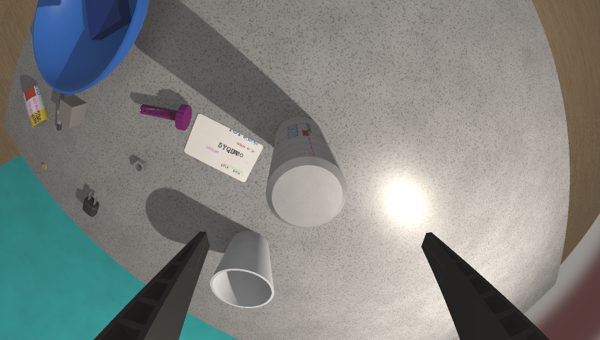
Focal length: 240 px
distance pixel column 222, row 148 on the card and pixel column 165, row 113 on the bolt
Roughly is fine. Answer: approx. 8 centimeters
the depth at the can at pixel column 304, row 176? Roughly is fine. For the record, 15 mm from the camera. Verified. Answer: 15 mm can't be right. It looks like about 15 centimeters.
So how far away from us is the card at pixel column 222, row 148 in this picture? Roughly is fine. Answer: approx. 27 centimeters
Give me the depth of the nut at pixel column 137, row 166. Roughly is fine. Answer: approx. 28 centimeters
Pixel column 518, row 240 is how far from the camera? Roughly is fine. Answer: approx. 38 centimeters
